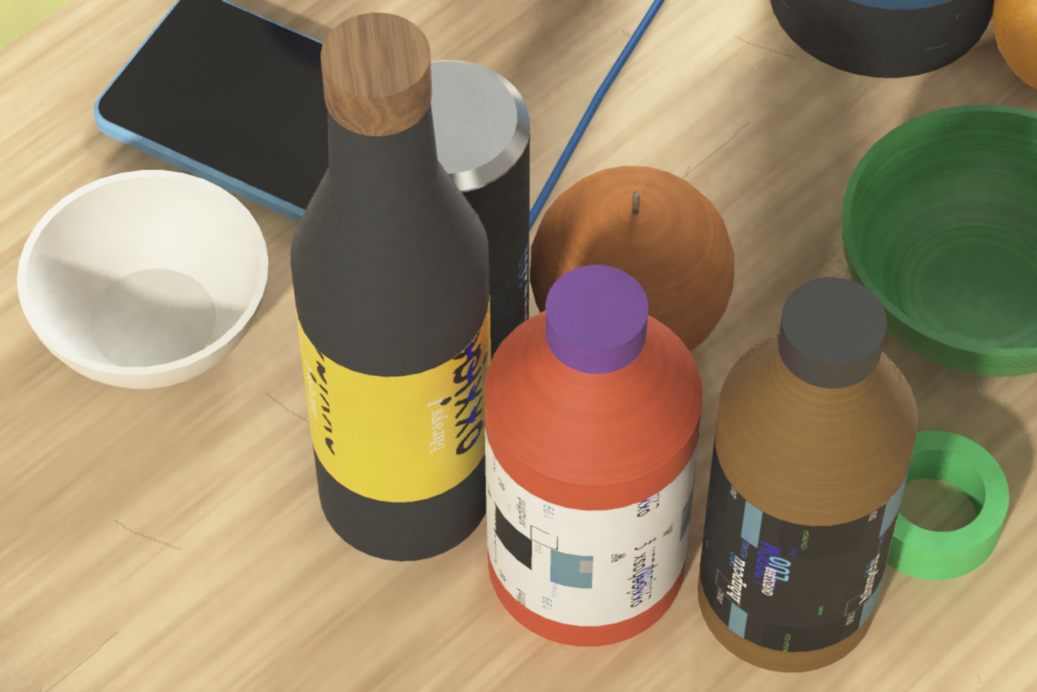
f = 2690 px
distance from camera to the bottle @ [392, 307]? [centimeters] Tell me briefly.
Roughly 79 cm.
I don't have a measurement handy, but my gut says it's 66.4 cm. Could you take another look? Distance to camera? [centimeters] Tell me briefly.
Estimated at 79 cm.
